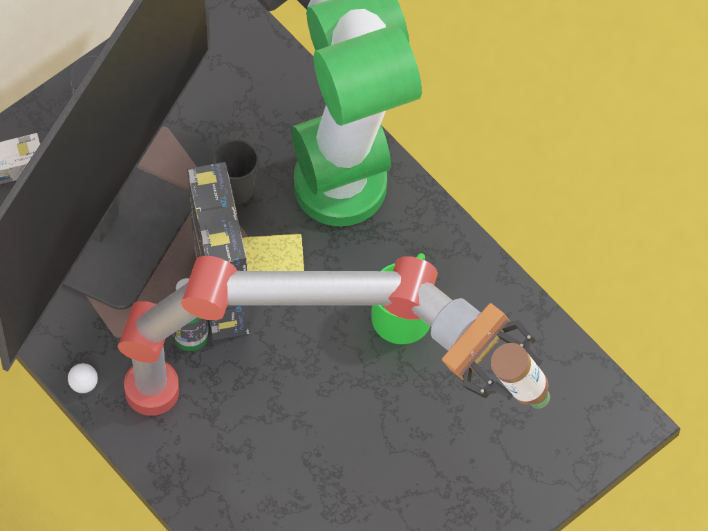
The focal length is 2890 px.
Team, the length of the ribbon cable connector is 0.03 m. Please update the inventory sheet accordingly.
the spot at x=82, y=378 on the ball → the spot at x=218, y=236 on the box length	0.3 m
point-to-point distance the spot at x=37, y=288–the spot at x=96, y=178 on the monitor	0.18 m
